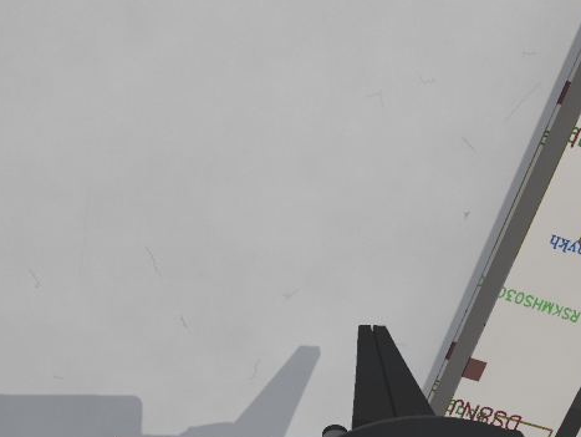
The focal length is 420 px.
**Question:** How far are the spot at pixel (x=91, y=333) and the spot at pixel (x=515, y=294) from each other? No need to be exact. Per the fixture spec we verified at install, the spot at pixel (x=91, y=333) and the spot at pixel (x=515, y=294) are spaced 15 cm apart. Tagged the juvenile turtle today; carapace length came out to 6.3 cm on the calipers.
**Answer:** 15 cm.

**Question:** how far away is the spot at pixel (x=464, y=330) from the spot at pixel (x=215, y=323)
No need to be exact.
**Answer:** About 9 cm.

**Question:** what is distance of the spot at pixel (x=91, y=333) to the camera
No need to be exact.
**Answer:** About 15 cm.

